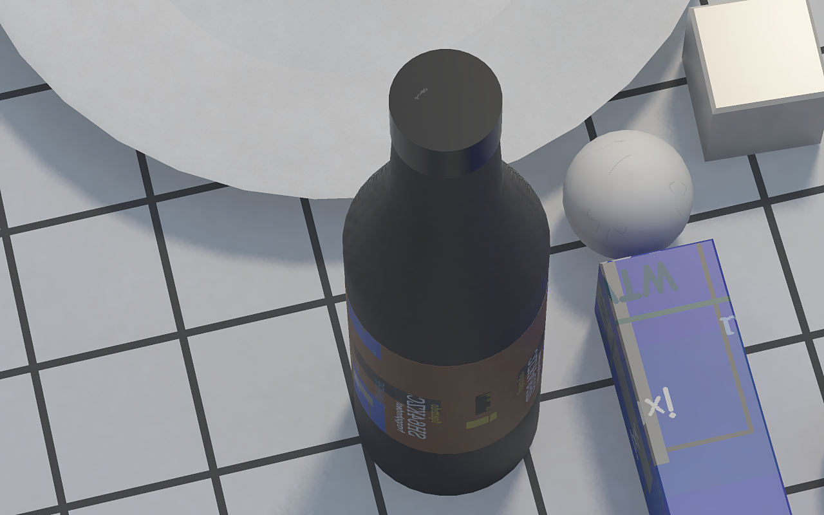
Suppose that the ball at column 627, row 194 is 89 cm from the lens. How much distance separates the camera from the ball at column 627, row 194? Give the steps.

Depth ≈ 89.0 cm, as given
So the depth is 89.0 cm.
